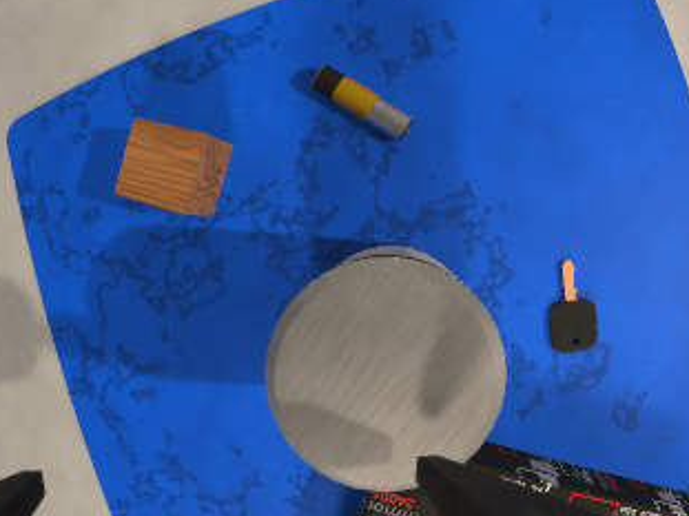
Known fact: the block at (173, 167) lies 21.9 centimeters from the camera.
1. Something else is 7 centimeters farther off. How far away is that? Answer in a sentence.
That comes to 28.9 centimeters.
